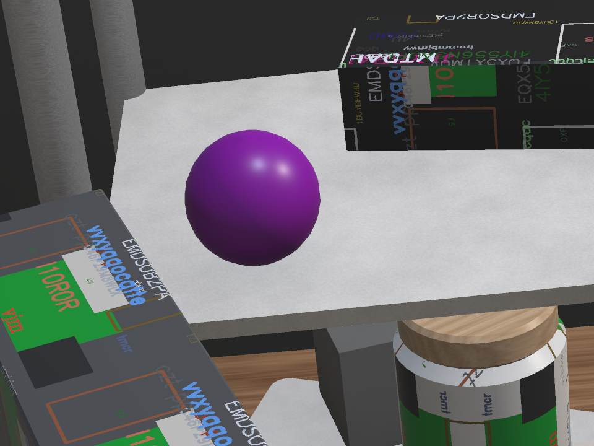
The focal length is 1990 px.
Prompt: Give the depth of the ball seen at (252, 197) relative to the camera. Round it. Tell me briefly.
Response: 66 cm or so.

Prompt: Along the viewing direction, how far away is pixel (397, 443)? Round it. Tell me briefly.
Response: Somewhere near 94 cm.

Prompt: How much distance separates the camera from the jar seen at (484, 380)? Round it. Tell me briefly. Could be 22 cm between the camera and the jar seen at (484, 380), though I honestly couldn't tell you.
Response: Somewhere near 77 cm.

